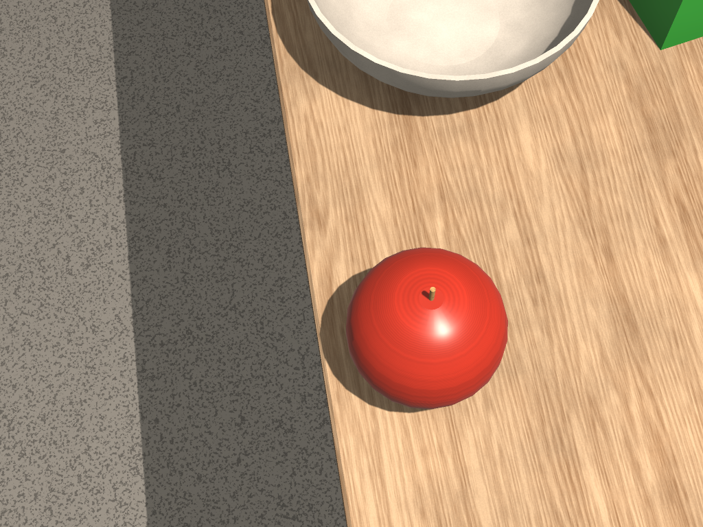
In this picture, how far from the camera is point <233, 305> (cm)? About 153 centimetres
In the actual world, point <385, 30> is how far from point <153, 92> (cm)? About 117 centimetres
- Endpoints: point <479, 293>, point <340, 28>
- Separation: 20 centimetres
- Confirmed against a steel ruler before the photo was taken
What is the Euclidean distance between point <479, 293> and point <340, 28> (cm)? 20 centimetres
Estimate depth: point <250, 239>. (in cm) About 152 centimetres
